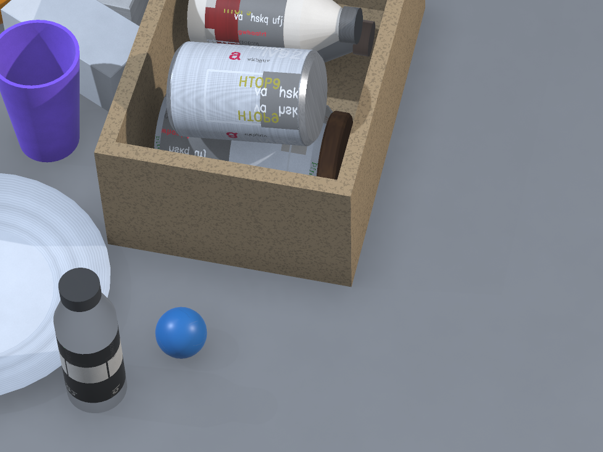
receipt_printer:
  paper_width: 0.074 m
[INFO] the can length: 0.13 m
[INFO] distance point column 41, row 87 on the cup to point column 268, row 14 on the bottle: 0.19 m
